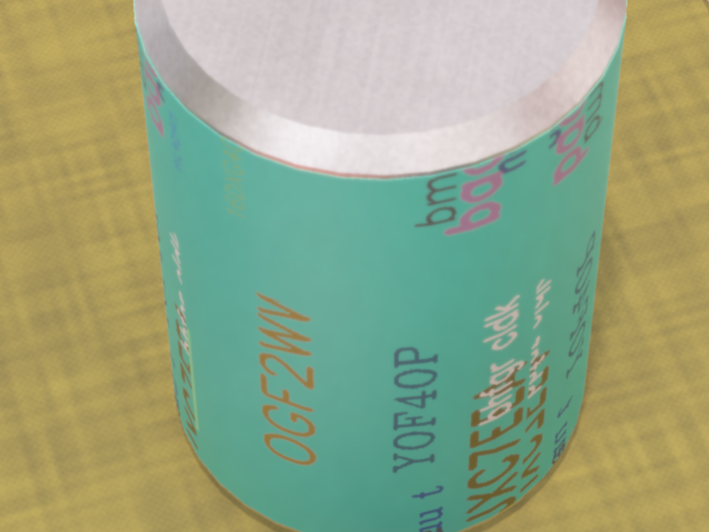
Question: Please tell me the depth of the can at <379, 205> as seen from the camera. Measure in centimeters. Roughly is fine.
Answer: Around 38 centimetres.

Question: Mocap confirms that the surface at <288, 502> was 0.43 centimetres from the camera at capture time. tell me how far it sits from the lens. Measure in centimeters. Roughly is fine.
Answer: Roughly 45 centimetres. The 0.43 centimetres figure must have the wrong number or unit.

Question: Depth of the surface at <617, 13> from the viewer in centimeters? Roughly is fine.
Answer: Around 39 centimetres.

